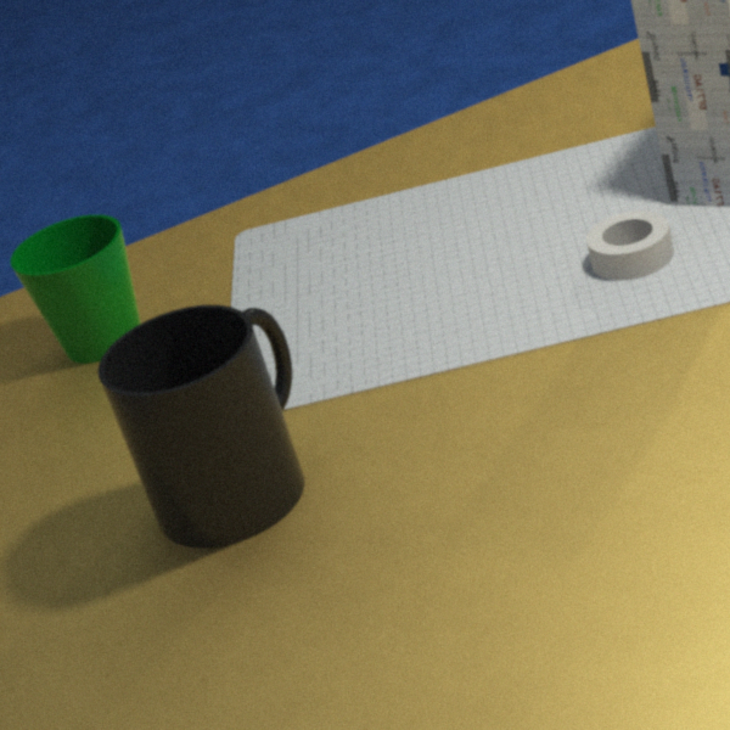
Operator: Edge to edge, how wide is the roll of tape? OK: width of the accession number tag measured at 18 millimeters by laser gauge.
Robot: roughly 51 millimeters
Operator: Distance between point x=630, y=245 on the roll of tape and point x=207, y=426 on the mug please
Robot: Roughly 311 millimeters.
